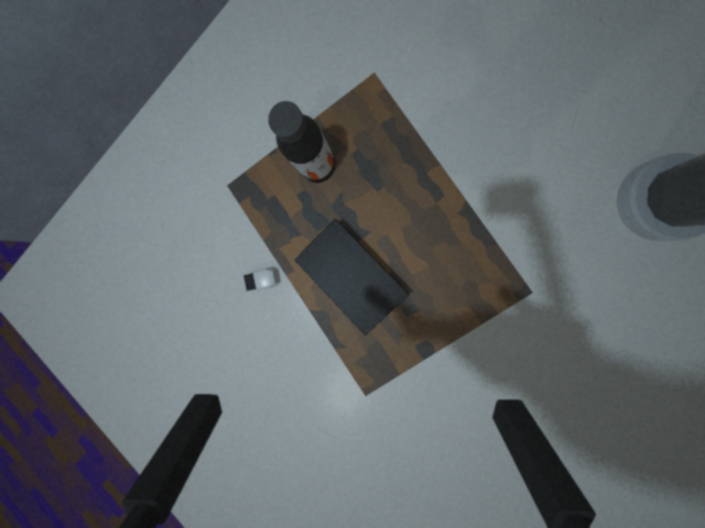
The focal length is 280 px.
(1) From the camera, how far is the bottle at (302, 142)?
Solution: 10 inches
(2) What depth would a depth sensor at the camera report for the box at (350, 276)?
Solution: 12.6 inches
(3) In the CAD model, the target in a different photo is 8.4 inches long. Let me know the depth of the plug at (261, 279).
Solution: 13.4 inches
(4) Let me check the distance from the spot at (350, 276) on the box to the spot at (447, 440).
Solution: 9.1 inches
